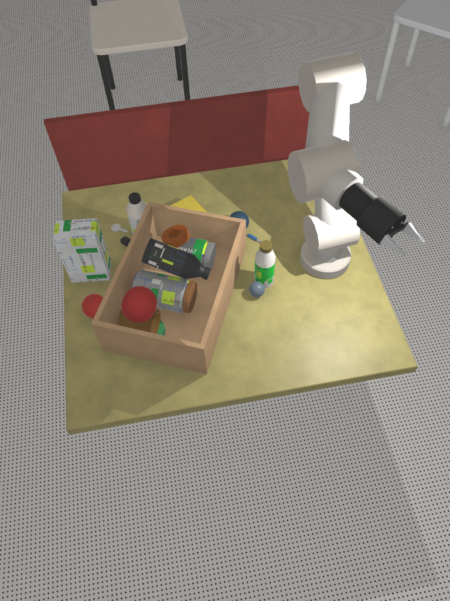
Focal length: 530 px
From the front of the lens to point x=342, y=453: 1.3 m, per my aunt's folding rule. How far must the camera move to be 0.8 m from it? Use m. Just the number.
0.5

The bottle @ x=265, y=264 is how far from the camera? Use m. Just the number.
0.92

